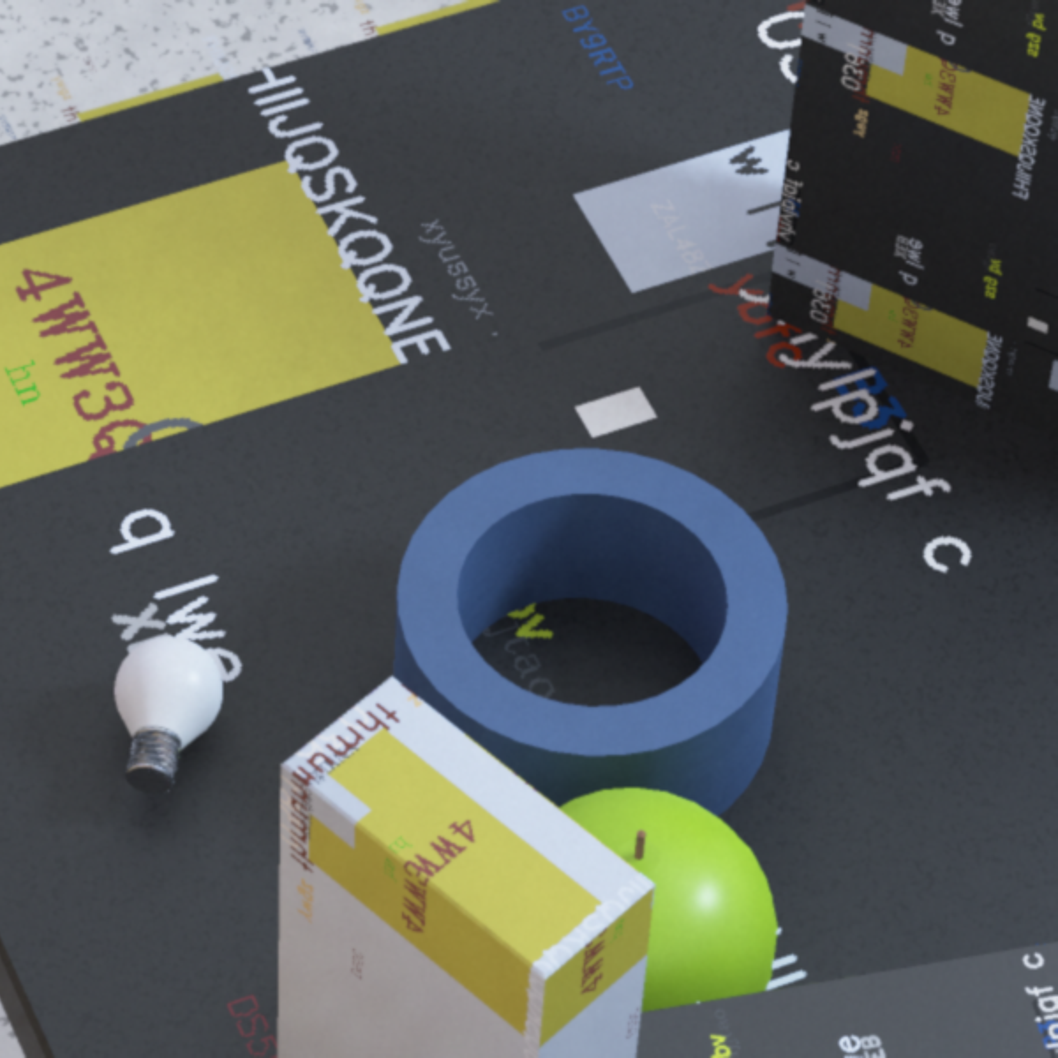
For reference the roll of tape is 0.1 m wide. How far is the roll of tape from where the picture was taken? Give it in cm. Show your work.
Actual size ≈ 10.0 cm (given)
Endpoints: (397, 618), (783, 639)
Size in pixels = √((783 - 397)² + (639 - 618)²) = 387 px
Focal length ≈ 5000 px
Distance from the camera = focal length × actual size / size in pixels = 5000 × 10.0 / 387 = 129.2 cm
